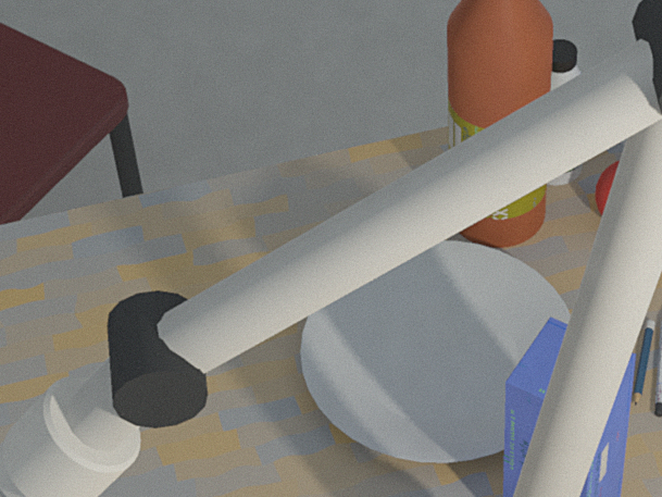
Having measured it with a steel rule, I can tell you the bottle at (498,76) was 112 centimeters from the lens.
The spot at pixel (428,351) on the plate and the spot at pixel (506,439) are 16 centimeters apart.
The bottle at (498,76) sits 112 centimeters from the camera.
